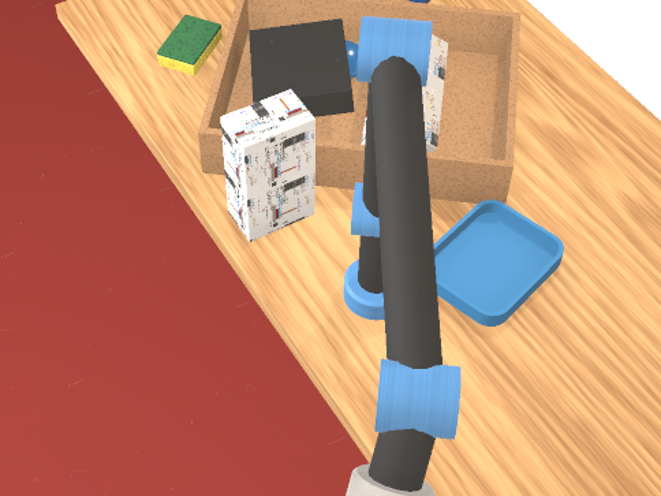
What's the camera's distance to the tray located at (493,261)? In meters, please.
Around 1.4m.

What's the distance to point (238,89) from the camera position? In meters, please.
It's 1.59m away.

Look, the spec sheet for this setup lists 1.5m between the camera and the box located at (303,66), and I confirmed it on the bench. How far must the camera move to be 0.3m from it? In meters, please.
It works out to 1.2m.

